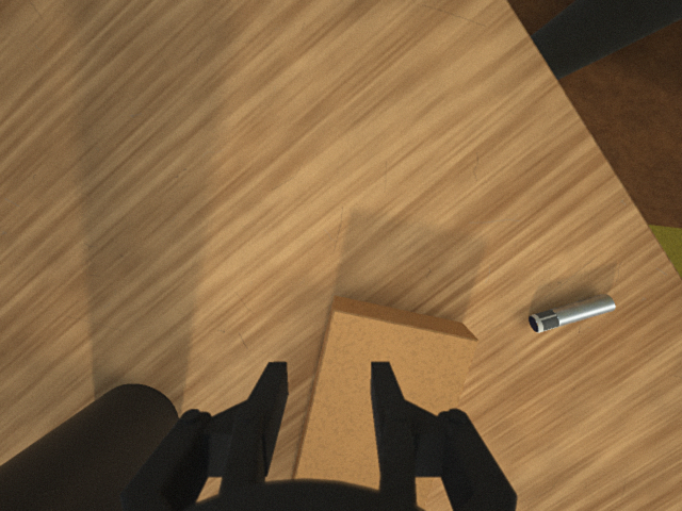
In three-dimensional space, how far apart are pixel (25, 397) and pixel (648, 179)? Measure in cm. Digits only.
85.9
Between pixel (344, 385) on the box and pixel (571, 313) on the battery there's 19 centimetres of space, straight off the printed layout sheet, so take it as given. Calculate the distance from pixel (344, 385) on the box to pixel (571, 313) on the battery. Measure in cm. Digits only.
19
